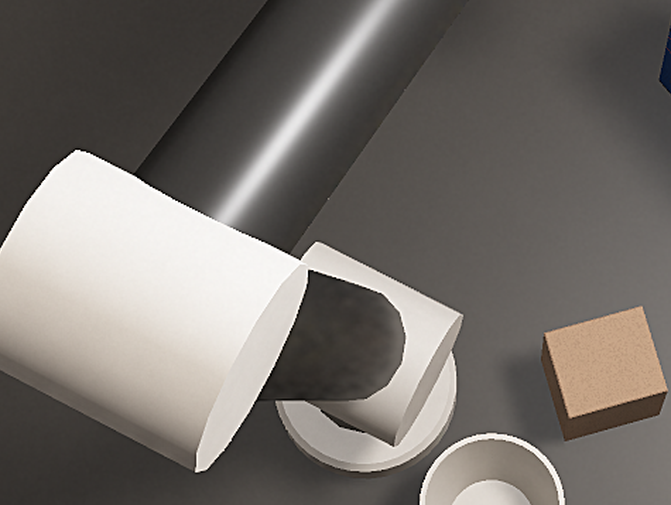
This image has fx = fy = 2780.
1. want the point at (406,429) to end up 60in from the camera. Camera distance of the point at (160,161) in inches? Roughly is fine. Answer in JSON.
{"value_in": 40}
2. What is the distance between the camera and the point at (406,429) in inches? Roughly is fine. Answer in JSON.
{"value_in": 63}
